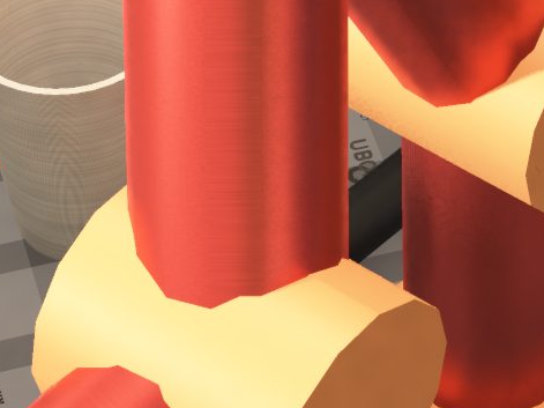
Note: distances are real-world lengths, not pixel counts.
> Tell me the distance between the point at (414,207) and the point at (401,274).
154 mm.
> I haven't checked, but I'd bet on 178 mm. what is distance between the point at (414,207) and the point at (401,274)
154 mm.
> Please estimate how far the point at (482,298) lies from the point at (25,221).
221 mm.
